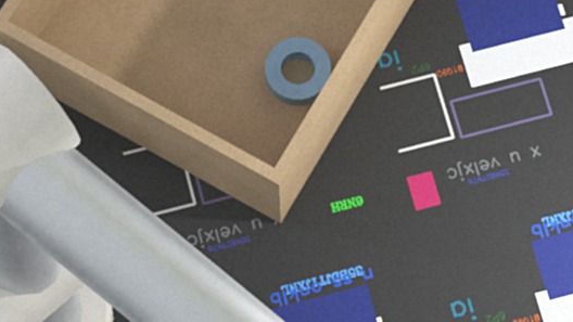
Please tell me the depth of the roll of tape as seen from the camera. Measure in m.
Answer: Around 2.54 m
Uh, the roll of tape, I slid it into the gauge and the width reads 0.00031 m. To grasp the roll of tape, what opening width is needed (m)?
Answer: Roughly 0.06 m. The 0.00031 m figure must have the wrong number or unit.
